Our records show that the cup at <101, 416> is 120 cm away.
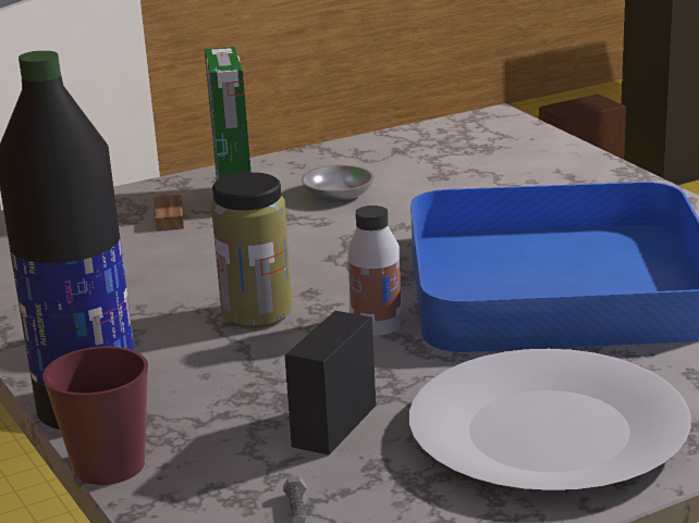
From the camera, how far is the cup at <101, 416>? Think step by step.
Distance from the camera = 120.0 cm (from the question)
Answer: 120.0 cm
